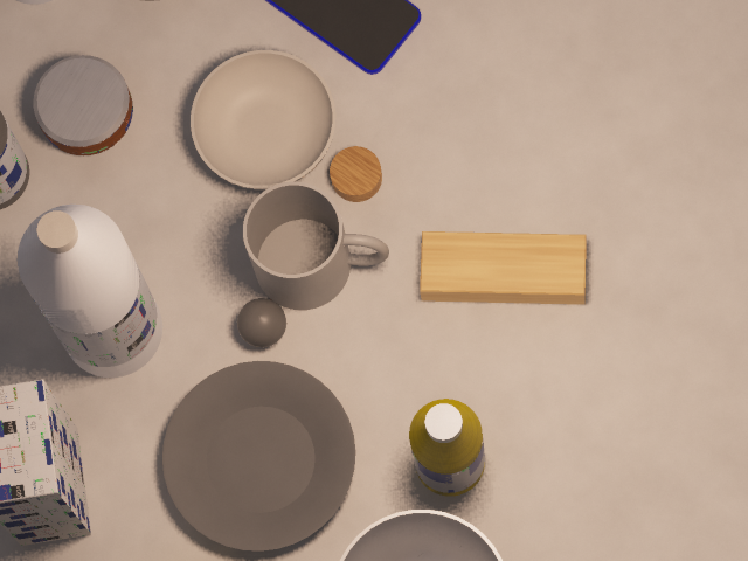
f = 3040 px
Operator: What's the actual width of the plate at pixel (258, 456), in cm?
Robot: 16
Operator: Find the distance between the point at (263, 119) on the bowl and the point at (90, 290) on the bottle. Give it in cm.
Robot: 35
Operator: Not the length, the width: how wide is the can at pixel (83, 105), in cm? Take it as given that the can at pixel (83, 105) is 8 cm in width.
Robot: 8
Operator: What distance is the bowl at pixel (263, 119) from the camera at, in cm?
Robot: 256
